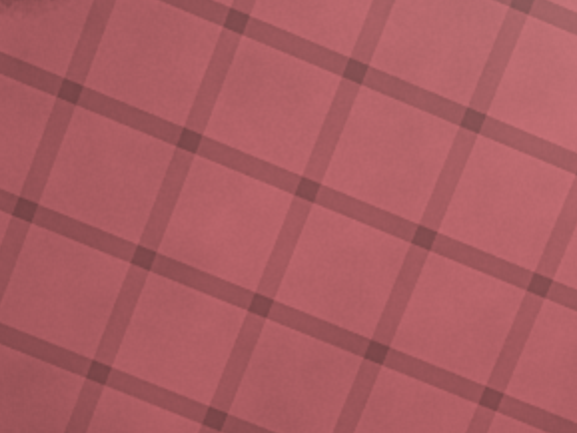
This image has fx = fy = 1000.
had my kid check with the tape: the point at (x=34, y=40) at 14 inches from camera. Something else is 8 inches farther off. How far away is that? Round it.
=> 22 inches
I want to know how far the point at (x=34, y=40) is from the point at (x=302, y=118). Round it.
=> 4 inches
